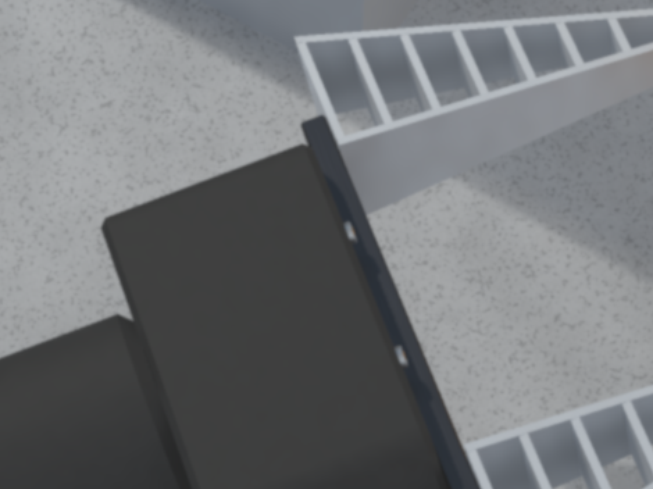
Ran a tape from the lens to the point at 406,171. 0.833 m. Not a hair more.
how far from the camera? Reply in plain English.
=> The camera sees the point at 406,171 at a depth of 0.833 m.
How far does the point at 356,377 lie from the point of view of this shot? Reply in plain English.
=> Relative to the camera, the point at 356,377 sits at a depth of 0.765 m.
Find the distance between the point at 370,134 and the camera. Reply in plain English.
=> Relative to the camera, the point at 370,134 sits at a depth of 0.815 m.
